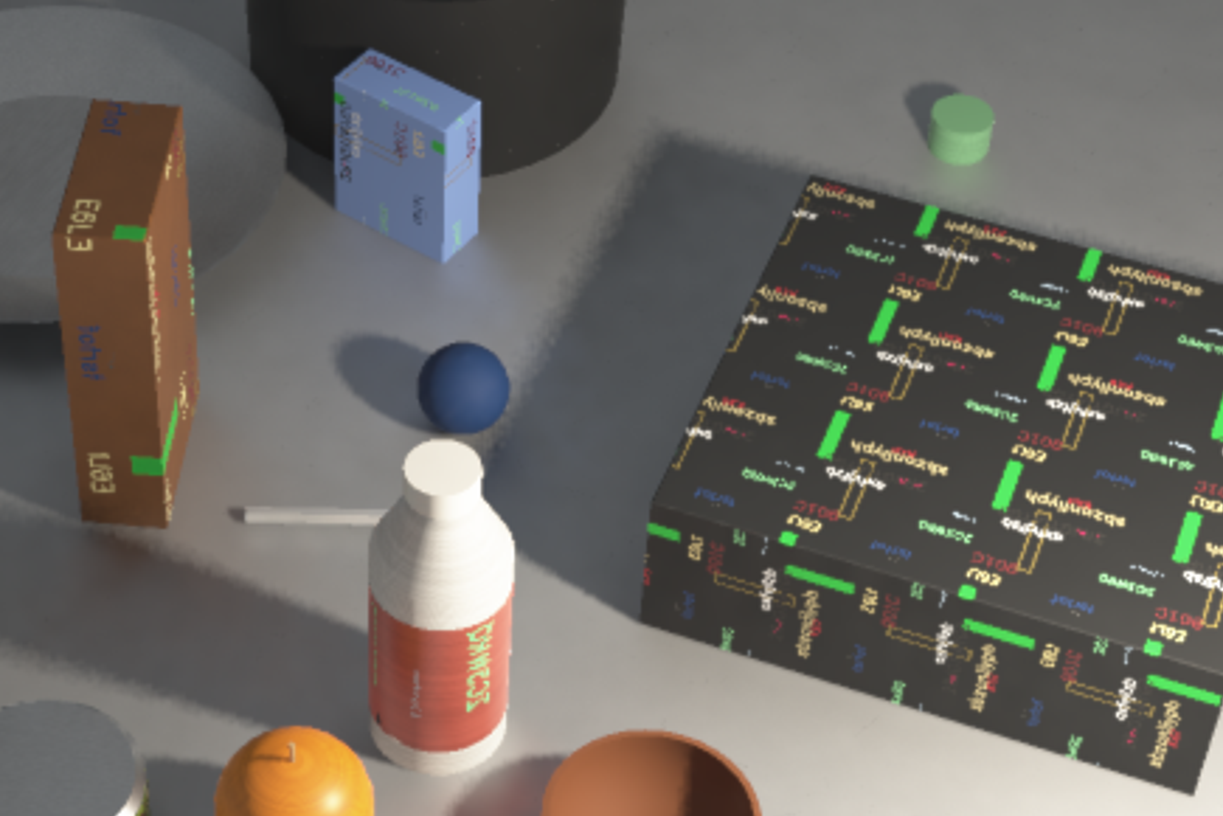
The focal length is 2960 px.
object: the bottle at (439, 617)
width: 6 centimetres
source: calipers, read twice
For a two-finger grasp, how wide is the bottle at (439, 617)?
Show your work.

Actual size ≈ 6.0 cm, as given
No estimate is needed, so the answer is 6.0 cm.
